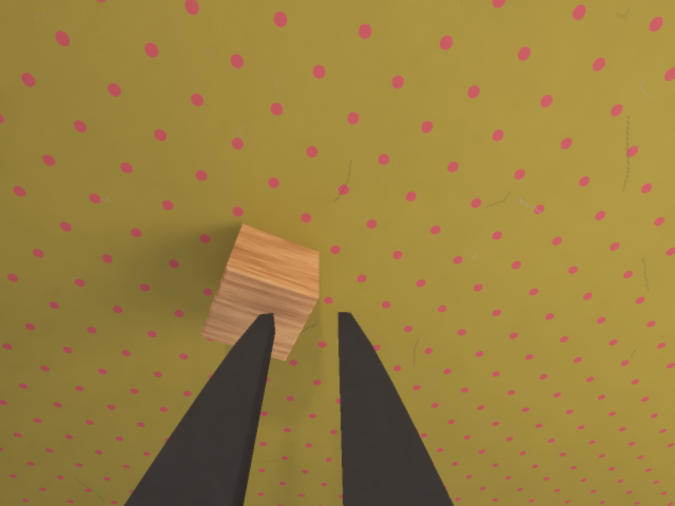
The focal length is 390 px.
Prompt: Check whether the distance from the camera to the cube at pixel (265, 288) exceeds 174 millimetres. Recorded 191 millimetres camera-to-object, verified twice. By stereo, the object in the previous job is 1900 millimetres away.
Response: yes

